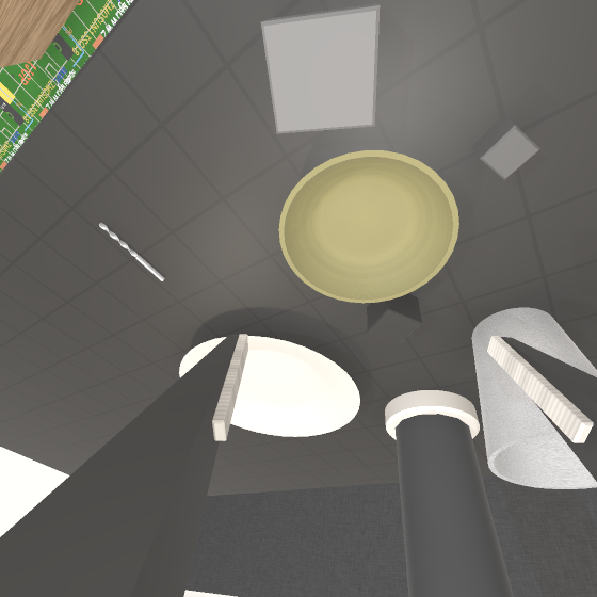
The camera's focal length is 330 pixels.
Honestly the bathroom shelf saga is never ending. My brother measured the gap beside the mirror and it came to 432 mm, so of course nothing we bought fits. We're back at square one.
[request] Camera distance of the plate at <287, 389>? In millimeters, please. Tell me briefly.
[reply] The plate at <287, 389> is at a depth of 349 millimeters.
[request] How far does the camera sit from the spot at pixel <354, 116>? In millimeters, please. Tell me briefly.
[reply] The distance from the camera to the spot at pixel <354, 116> is 147 millimeters.
